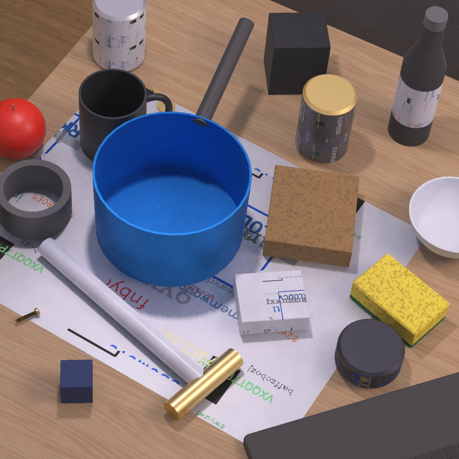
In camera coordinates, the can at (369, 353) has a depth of 1.8 m.
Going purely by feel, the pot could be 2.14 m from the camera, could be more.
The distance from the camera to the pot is 1.96 m.
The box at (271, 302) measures 0.09 m across.
